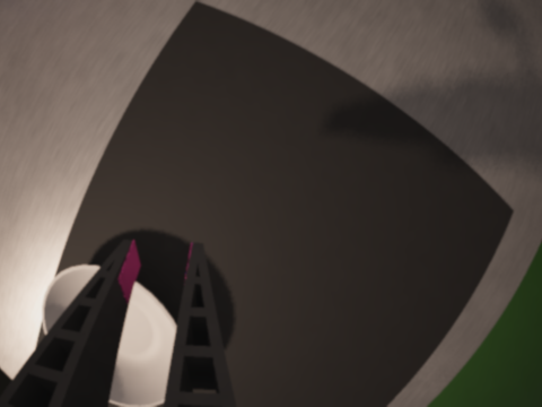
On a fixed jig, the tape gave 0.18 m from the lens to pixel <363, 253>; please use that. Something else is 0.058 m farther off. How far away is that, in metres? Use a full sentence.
That would be 0.238 m.

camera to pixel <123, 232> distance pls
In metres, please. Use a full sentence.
Along the camera's viewing axis, pixel <123, 232> is 0.174 m out.

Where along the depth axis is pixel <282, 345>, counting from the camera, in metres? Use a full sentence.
The distance from the camera to pixel <282, 345> is 0.184 m.

